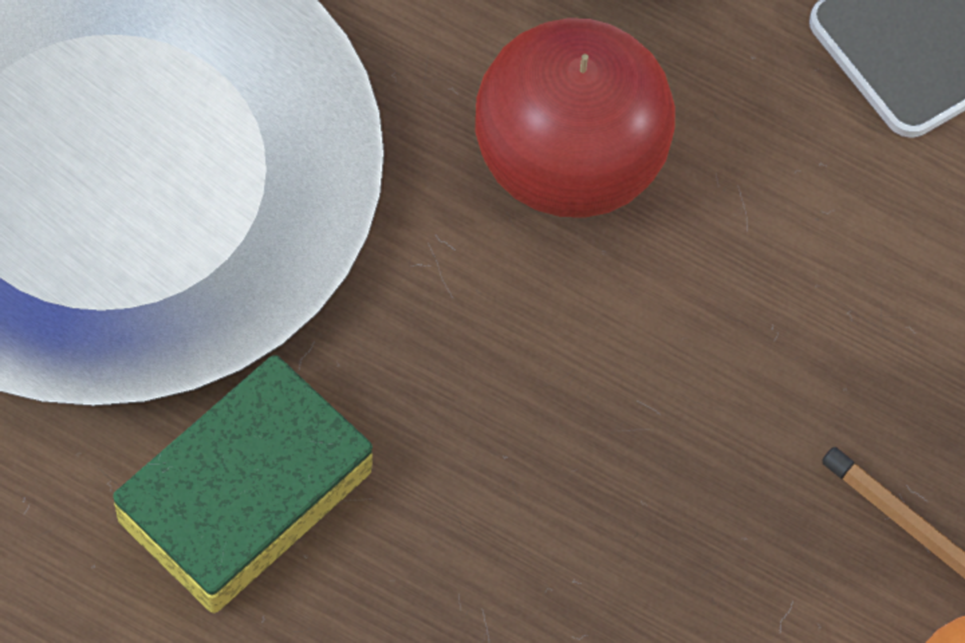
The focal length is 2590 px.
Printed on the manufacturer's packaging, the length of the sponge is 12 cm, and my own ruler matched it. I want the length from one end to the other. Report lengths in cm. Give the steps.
Real span ≈ 12.0 cm, as given
Answer: 12.0 cm
